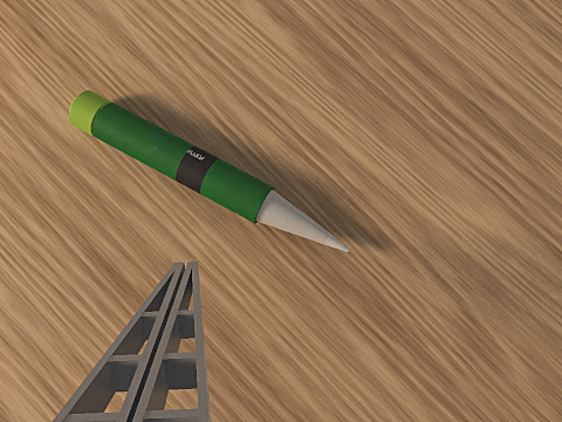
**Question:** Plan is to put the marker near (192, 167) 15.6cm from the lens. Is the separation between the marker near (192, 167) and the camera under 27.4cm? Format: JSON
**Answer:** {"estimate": true}

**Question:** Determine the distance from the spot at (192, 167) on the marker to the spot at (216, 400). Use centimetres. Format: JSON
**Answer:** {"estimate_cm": 8.8}

